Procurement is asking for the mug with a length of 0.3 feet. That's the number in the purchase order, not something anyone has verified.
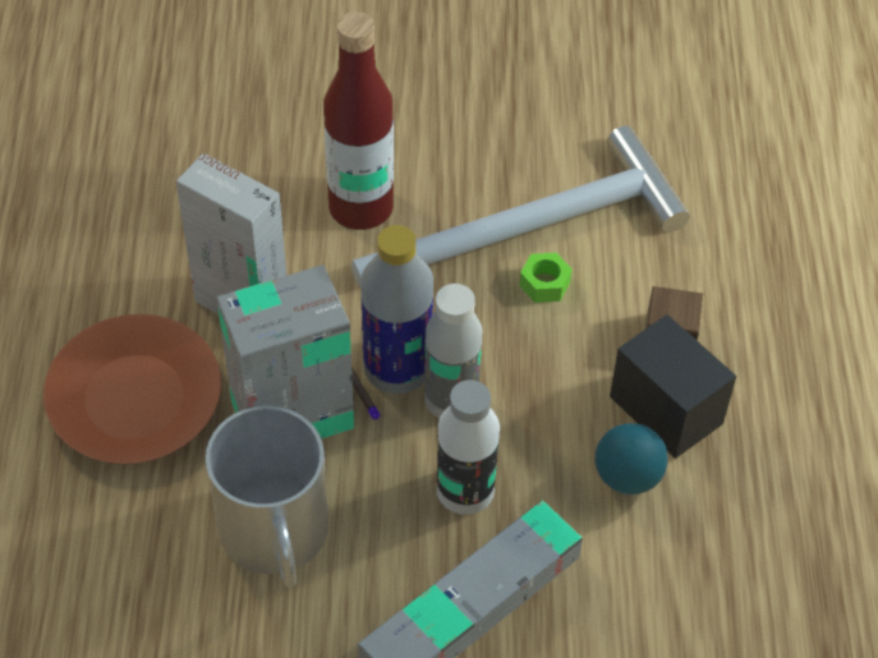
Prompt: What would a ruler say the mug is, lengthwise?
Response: 0.4 feet

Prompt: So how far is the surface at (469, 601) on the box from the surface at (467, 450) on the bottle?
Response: 0.4 feet

